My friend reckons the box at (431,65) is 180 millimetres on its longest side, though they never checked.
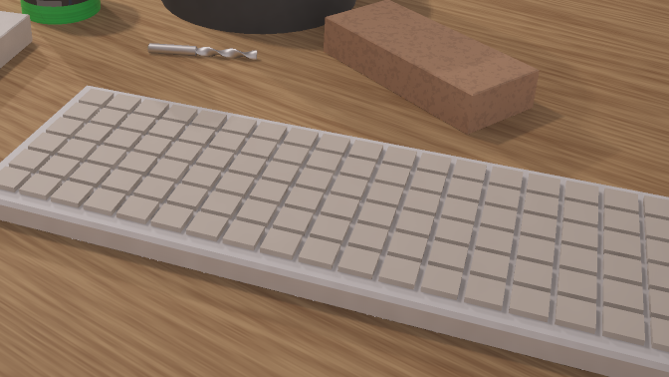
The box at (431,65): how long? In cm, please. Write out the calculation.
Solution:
Depth ≈ 58.8 cm
Opposite edges: (325, 19), (522, 111)
Size in pixels = √((522 - 325)² + (111 - 19)²) = 217 px
Focal length ≈ 870 px
True size = depth · size in pixels / focal length = 58.8 · 217 / 870 = 14.7 cm
